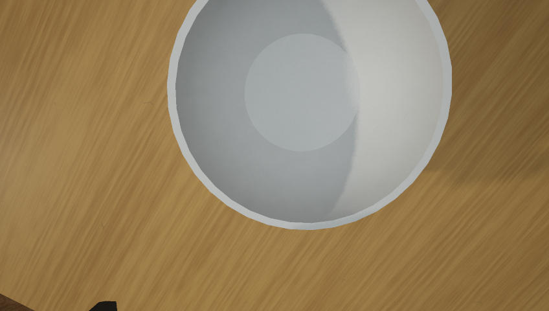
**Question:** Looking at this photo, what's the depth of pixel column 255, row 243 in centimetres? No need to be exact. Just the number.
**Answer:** 17

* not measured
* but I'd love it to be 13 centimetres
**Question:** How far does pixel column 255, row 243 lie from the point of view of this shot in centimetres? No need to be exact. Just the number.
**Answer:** 17

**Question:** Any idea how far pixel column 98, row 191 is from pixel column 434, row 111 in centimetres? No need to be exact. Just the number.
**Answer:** 16

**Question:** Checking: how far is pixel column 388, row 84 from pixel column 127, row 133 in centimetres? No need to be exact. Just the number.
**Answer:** 12

